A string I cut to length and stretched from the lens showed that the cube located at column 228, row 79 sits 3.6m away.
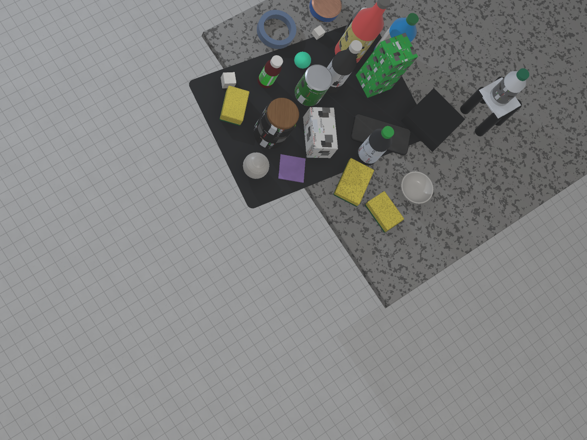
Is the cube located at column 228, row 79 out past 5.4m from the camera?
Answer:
no
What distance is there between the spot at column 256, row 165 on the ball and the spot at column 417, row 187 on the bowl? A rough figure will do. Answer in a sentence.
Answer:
I get 0.5m.
